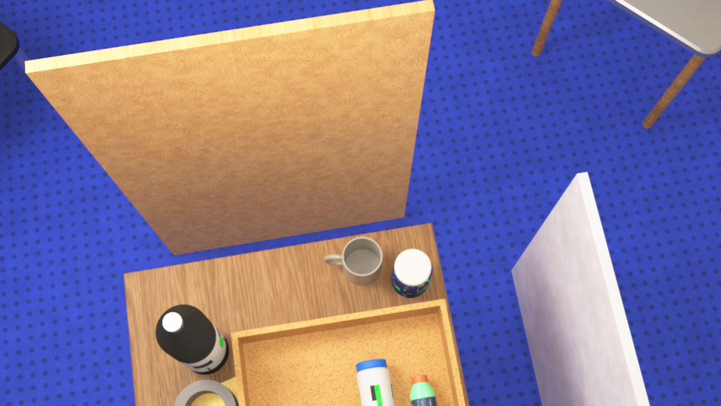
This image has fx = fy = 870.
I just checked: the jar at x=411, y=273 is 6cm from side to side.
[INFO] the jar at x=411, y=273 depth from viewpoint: 135cm
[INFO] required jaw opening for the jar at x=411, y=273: 6cm
